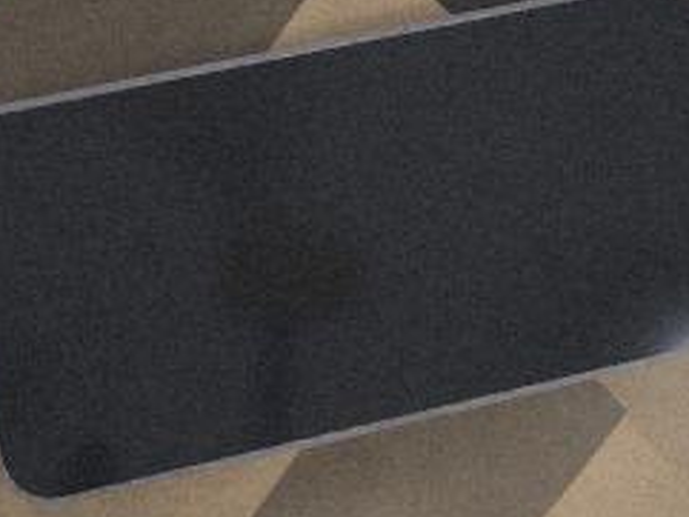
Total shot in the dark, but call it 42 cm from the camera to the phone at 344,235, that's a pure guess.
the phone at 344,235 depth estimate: 15.7 cm
